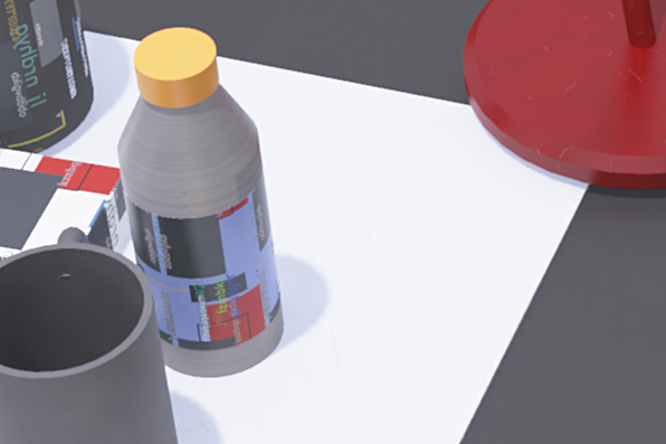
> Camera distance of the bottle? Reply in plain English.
It's about 1120 mm away.
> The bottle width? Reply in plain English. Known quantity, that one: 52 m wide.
It looks closer to 52 mm, so I'd double-check that 52 m.
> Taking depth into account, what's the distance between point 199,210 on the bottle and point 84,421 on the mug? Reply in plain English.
Just about 95 mm.
